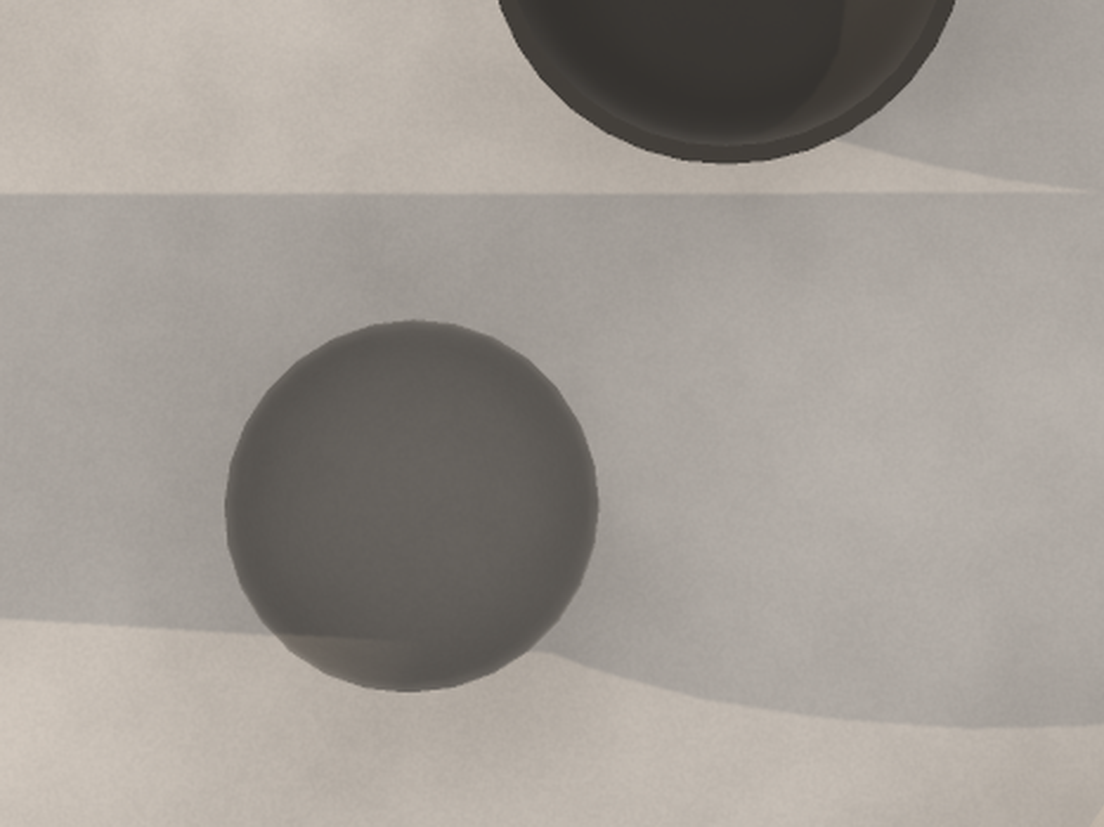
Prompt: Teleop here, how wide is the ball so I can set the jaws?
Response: about 5.5 cm

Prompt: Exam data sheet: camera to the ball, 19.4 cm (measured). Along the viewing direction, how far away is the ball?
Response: 19.4 cm

